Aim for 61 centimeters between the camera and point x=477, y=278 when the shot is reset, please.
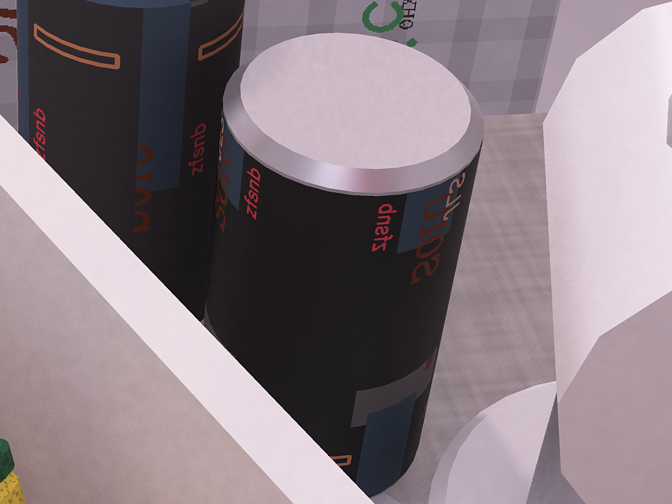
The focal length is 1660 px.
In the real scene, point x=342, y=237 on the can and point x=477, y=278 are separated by 16.2 centimeters, point to point.
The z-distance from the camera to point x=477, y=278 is 55.7 centimeters.
